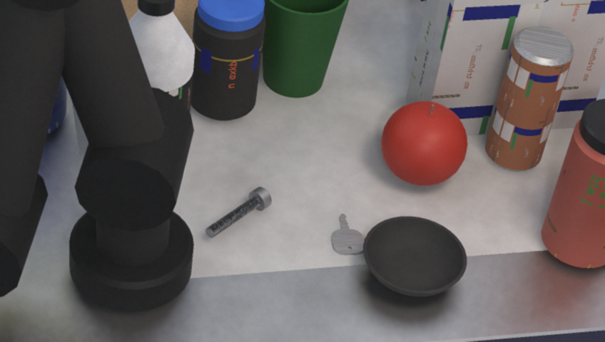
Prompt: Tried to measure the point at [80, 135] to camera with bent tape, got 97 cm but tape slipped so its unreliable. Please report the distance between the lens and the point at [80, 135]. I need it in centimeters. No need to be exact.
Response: 131

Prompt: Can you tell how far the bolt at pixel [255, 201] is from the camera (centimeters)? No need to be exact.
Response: 126

